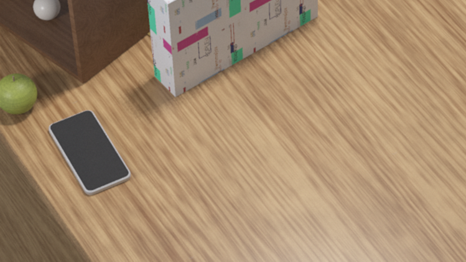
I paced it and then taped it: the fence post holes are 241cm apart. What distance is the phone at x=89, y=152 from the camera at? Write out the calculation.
Physical size ≈ 7.1 cm
Edges: (68, 164), (109, 140)
Size in the image = √((109 − 68)² + (164 − 140)²) = 48 px
Focal length ≈ 1790 px
Distance from the camera = focal length × physical size / size in the image = 1790 × 7.1 / 48 = 264.8 cm
